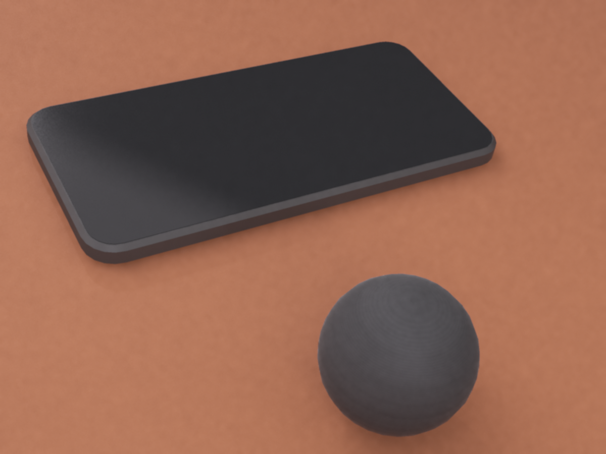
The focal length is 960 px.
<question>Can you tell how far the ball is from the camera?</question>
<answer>23.4 centimetres</answer>
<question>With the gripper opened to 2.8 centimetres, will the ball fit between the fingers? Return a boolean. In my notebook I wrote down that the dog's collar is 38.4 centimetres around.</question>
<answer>false</answer>
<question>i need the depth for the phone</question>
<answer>33.1 centimetres</answer>
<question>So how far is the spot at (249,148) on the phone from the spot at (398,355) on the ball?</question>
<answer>12.1 centimetres</answer>
